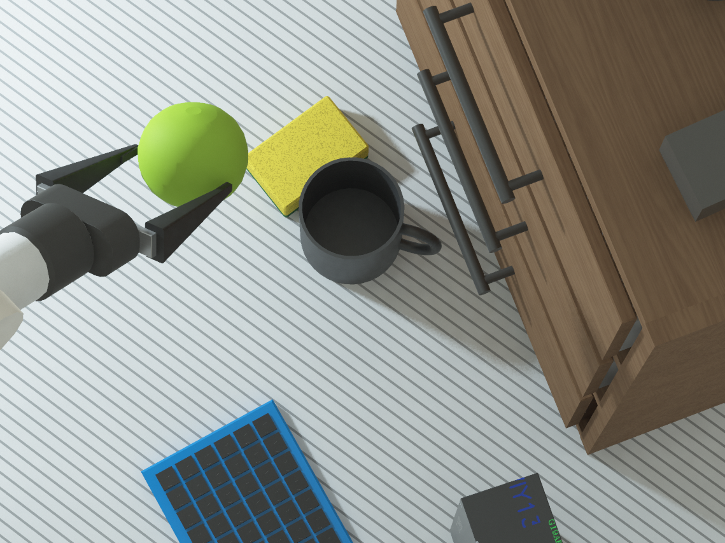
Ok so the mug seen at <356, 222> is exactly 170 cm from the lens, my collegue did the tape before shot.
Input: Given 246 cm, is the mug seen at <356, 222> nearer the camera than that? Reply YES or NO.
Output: YES
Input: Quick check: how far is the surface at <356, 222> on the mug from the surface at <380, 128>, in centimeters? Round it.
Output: around 7 cm
